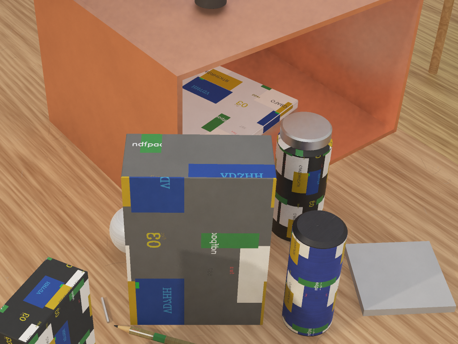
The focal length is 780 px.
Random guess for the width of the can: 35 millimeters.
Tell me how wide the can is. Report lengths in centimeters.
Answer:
Just about 5.1 centimetres.
